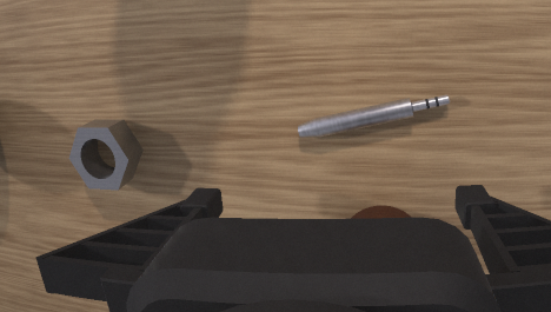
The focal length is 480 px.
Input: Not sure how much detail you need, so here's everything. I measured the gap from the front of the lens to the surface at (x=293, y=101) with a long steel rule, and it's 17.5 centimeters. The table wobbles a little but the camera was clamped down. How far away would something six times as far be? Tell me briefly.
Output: That would be 105 centimeters.
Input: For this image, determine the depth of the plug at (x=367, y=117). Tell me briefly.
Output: 16.4 centimeters from the camera.
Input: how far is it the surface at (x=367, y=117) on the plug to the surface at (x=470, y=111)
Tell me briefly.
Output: It comes to 3.9 centimeters.
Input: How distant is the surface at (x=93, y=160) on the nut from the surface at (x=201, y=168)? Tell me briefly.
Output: I get 4.8 centimeters.
